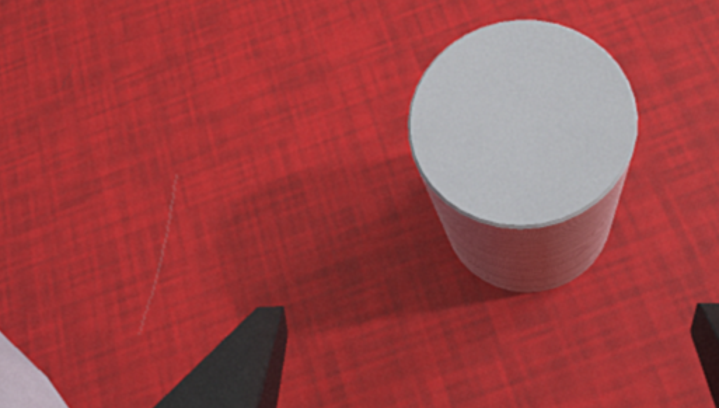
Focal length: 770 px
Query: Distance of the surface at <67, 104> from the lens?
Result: 26.4 cm
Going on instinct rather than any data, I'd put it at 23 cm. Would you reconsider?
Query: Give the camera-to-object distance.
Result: 26.4 cm
